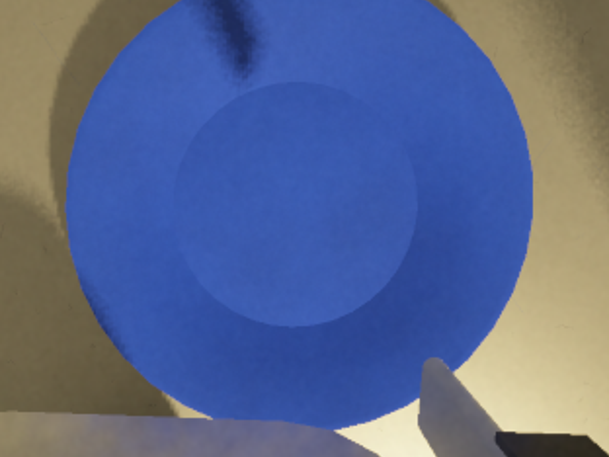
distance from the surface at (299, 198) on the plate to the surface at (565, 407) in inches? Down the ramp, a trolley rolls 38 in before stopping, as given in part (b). About 5.1 in
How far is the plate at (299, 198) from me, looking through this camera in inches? About 9.8 in
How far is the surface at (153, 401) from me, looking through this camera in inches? About 10.1 in
